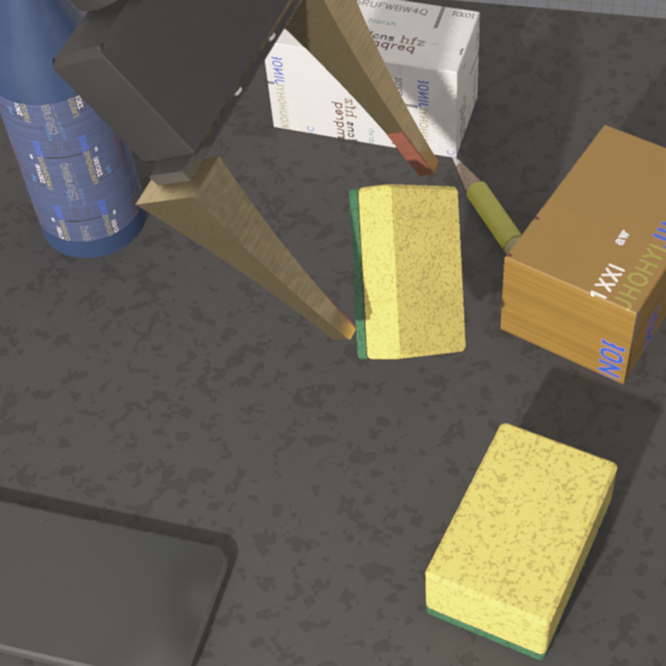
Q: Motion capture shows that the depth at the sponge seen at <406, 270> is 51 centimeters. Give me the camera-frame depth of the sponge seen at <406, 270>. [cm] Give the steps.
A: Distance = 51.0 cm (given)
So the depth is 51.0 cm.
